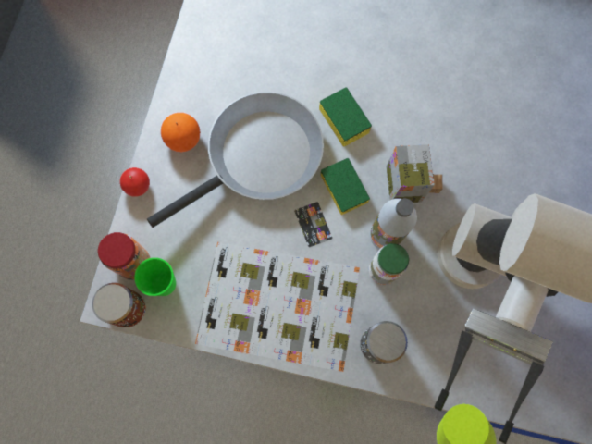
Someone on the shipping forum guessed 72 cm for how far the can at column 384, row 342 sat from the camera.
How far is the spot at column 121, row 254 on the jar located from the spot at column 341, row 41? roughly 68.3 cm
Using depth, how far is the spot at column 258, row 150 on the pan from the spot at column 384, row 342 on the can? roughly 48.6 cm
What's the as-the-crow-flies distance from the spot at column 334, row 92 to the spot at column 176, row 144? roughly 36.7 cm
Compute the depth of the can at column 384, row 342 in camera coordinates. roughly 106.7 cm
